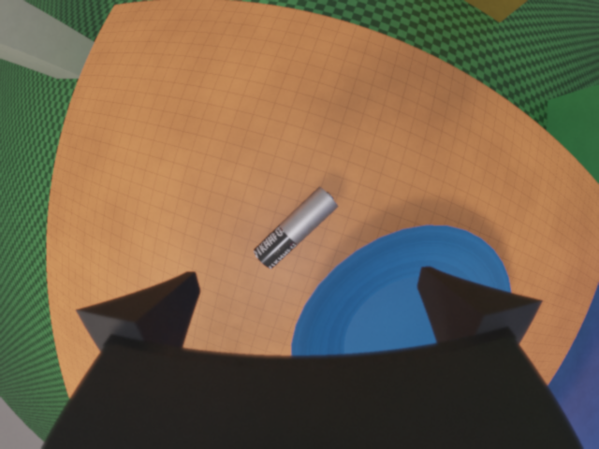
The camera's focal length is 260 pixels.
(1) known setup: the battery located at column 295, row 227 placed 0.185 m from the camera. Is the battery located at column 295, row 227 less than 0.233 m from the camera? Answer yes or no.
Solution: yes
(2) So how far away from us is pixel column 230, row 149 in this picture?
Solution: 0.199 m.
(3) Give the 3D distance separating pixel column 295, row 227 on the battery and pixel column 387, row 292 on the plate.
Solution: I get 0.098 m.
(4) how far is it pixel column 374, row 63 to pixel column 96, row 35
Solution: I get 1.657 m.
